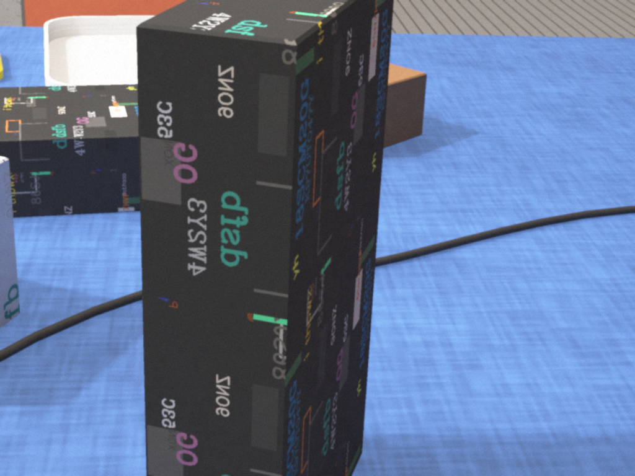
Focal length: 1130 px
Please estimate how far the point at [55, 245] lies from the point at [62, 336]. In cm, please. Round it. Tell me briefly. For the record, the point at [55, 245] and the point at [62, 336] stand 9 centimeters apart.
Straight line: 9 centimeters.
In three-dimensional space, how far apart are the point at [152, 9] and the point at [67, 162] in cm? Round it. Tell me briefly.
I get 313 centimeters.
